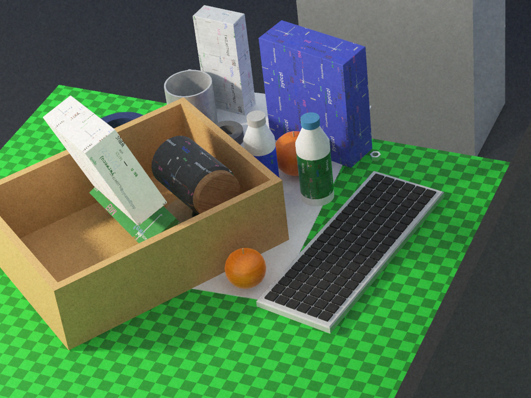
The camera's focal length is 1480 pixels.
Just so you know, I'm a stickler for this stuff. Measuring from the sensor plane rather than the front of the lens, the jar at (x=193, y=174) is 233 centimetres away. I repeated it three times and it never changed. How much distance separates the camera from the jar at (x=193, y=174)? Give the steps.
Depth ≈ 233.0 cm (given)
There's nothing to calculate: the depth is 233.0 cm.
